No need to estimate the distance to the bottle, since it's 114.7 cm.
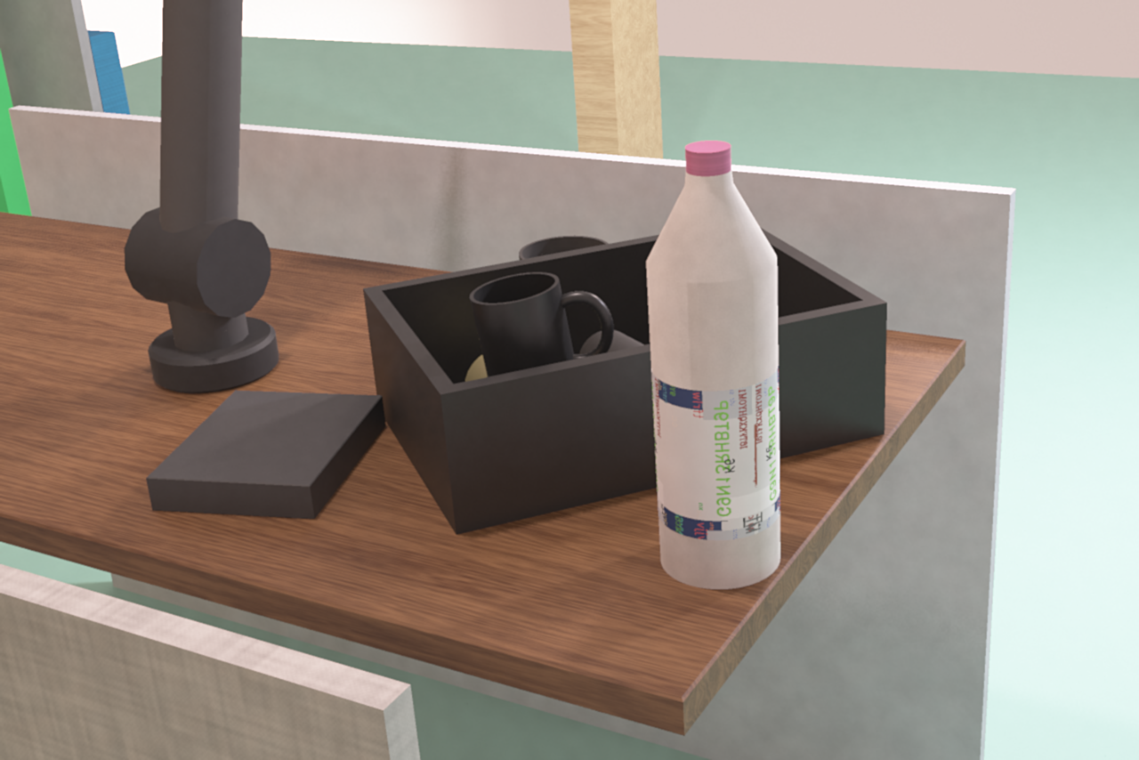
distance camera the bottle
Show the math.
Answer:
Distance from the camera ~ 114.7 cm (from the question)
Answer: 114.7 cm
